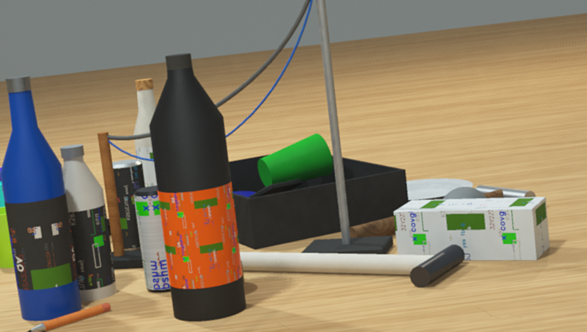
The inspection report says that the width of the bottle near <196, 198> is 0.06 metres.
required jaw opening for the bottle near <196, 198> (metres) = 0.06
